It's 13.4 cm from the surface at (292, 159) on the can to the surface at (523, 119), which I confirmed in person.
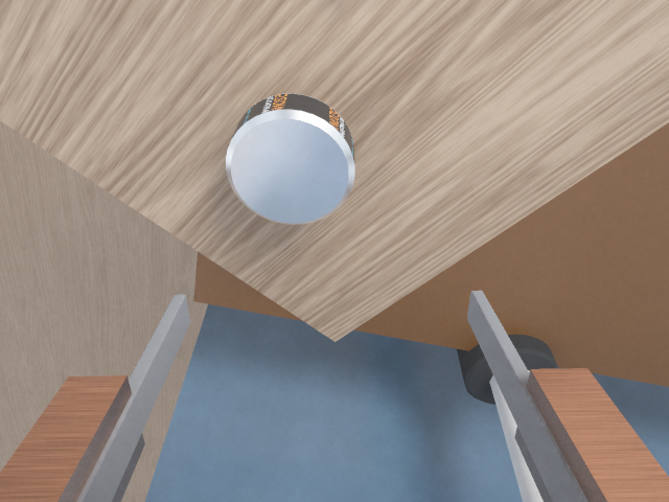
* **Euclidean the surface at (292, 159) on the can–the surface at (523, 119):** 13.4 cm.
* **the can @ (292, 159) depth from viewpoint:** 25.3 cm.
